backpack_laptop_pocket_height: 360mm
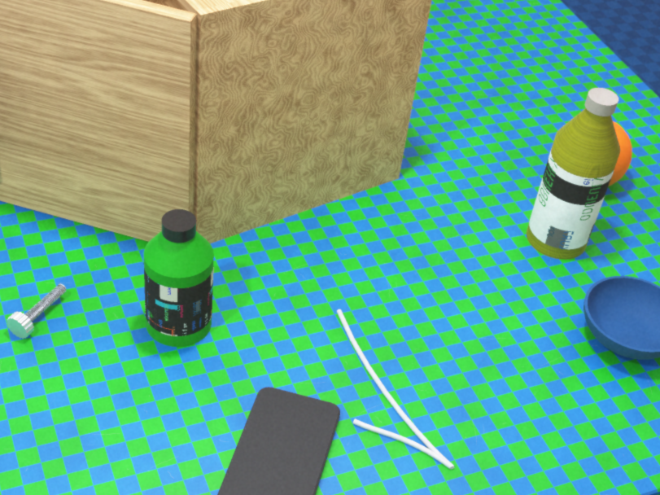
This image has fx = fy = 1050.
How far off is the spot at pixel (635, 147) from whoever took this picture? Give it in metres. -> Depth: 1.299 m.
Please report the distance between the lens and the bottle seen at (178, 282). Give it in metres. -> 0.928 m.
